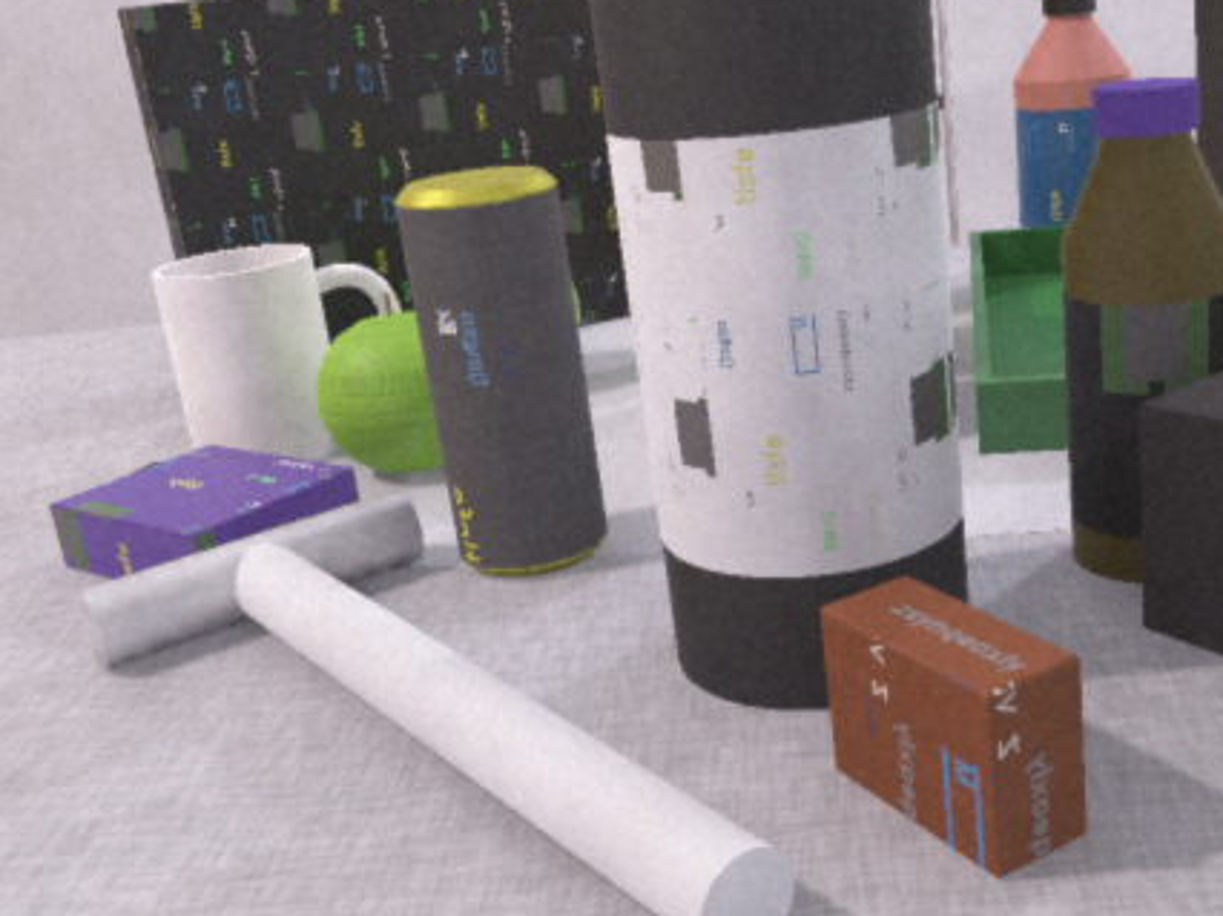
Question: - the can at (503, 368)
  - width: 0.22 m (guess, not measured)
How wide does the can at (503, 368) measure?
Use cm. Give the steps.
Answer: Depth ≈ 50.1 cm
Edges: (428, 384), (581, 361)
Span in the image = √((581 − 428)² + (384 − 361)²) = 155 px
Focal length ≈ 1500 px
Real span = depth × span in the image ÷ focal length = 50.1 × 155 ÷ 1500 = 5.2 cm
